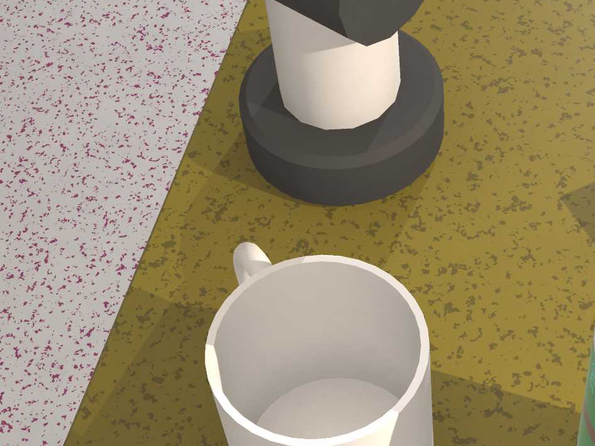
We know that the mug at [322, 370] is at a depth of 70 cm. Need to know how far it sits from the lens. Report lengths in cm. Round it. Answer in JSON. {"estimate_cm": 70}
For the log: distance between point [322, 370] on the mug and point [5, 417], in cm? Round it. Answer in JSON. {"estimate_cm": 136}
